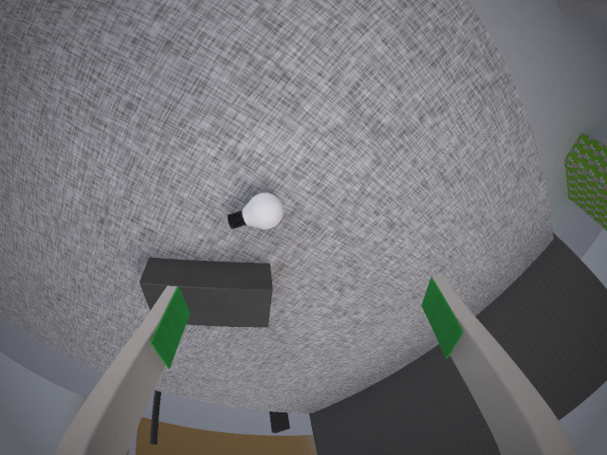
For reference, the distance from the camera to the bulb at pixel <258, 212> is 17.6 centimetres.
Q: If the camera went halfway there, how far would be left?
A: Going by the figure you gave, it's 8.8 centimetres.
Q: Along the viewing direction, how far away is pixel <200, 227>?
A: That's 20.3 centimetres.
